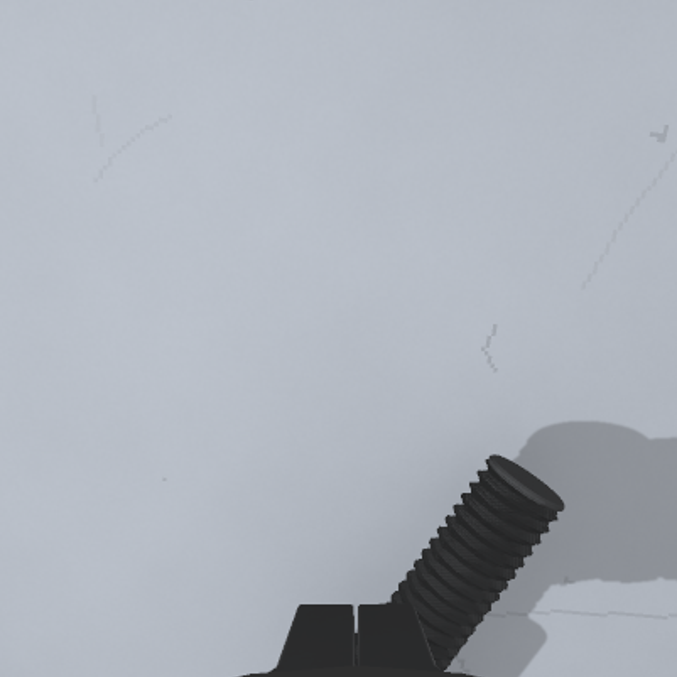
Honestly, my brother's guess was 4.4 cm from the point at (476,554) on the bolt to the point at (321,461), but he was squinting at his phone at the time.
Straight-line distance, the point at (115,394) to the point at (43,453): 1.8 cm.
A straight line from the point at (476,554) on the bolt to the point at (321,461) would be 3.4 cm long.
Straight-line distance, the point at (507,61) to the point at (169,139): 5.8 cm.
